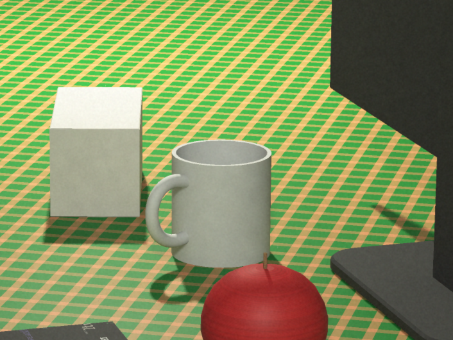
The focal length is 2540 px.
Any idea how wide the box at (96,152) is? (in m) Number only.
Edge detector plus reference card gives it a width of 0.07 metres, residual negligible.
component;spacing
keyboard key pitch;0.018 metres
0.07
